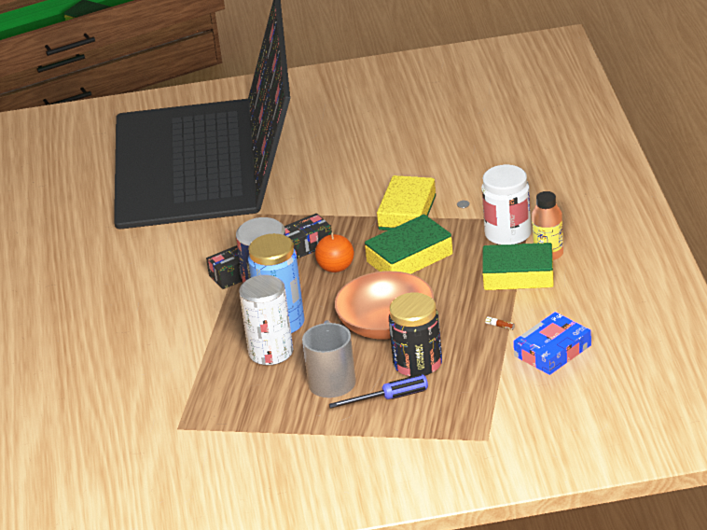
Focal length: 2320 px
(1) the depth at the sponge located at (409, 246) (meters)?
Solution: About 3.54 m from the camera.
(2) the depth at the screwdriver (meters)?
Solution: I'd estimate 3.29 m.
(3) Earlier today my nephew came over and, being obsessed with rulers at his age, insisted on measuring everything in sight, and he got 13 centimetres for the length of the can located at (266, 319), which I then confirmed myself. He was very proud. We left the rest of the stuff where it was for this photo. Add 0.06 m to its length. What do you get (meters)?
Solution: That comes to 0.19 m.
